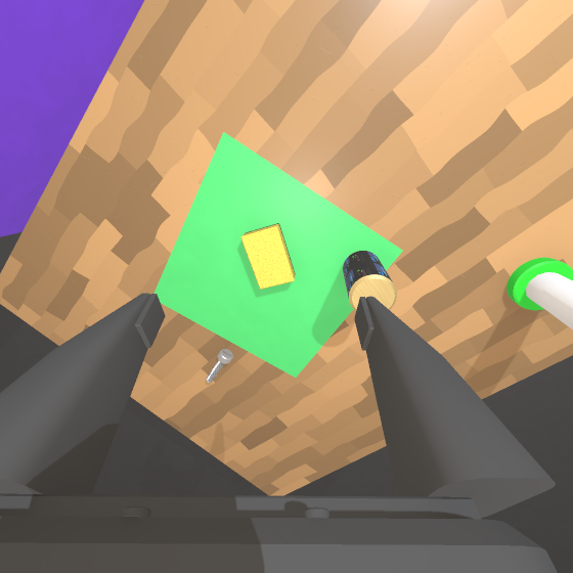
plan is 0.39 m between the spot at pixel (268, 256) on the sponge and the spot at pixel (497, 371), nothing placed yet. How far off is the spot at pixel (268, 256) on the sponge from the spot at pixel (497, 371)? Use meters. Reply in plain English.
They're about 0.513 m apart.
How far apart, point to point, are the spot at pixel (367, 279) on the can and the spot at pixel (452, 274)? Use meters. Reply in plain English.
I get 0.211 m.
